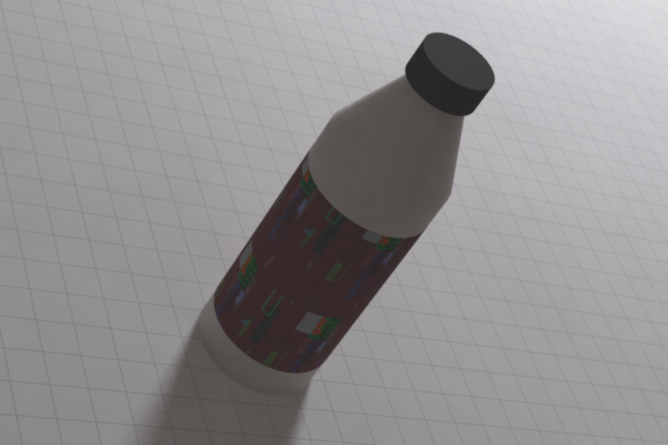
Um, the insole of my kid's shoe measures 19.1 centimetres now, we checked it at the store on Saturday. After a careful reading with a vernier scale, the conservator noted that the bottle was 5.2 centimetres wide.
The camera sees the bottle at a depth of 60.1 centimetres.
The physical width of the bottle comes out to 5.2 centimetres.
